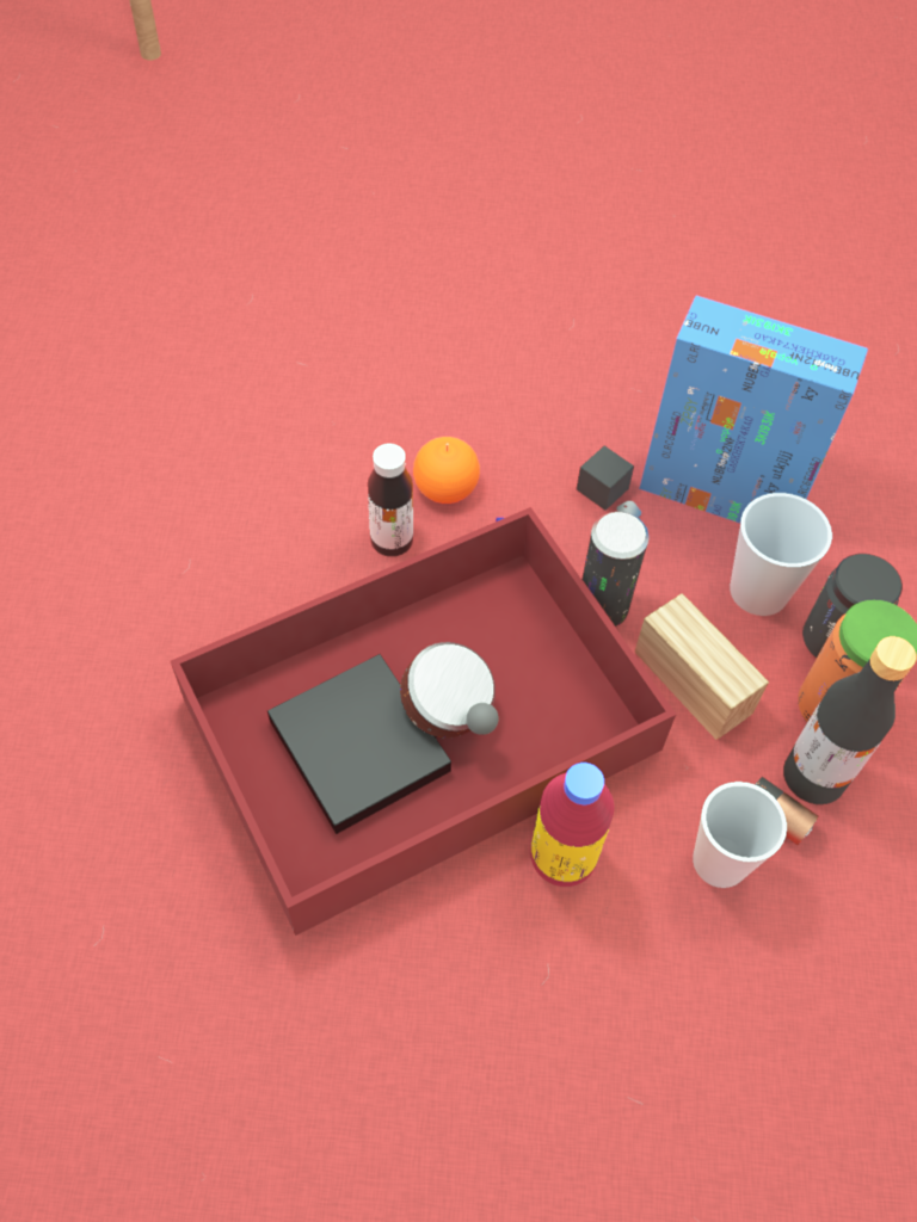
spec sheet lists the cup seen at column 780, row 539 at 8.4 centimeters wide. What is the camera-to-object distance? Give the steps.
Real size ≈ 8.4 cm (from the question)
Edges: (740, 528), (805, 578)
Apparent size = sqrt((805 - 740)^2 + (578 - 528)^2) = 82 px
Focal length ≈ 1220 px
Depth = focal length * real size / apparent size = 1220 * 8.4 / 82 = 125.0 cm
